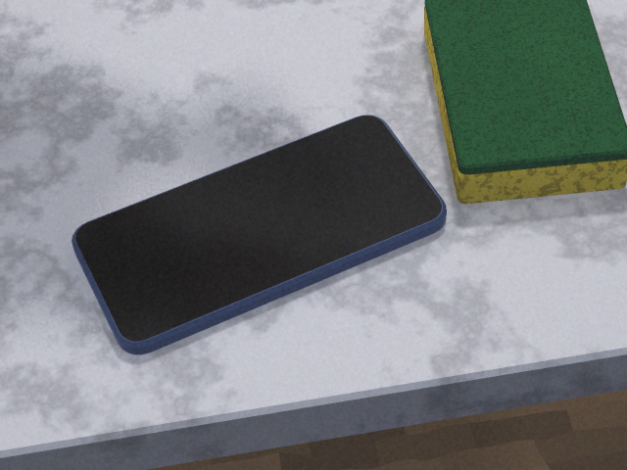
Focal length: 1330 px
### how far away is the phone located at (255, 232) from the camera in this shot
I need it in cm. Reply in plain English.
About 54.7 cm.

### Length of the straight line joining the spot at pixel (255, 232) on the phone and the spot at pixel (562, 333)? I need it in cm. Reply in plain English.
It's about 13.1 cm.

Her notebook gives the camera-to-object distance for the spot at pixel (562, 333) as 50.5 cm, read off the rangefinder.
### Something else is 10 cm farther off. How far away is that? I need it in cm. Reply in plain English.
That comes to 60.5 cm.

